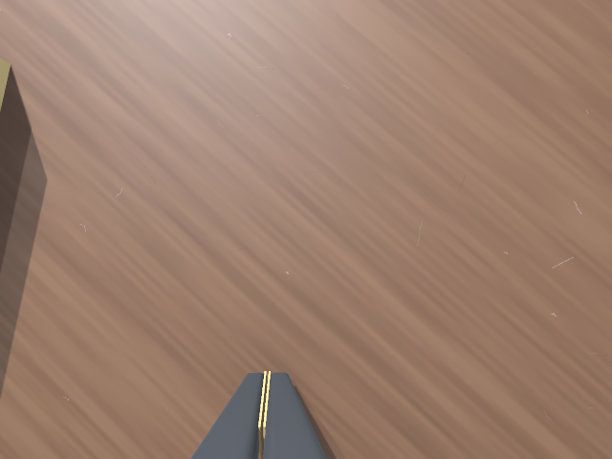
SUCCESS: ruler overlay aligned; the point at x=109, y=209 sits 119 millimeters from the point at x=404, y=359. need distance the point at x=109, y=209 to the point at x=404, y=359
119 millimeters
